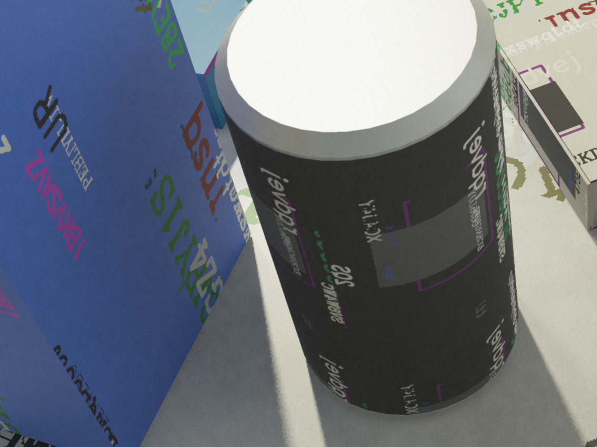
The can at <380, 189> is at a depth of 281mm.
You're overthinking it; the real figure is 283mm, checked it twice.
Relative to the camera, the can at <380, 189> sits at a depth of 283mm.
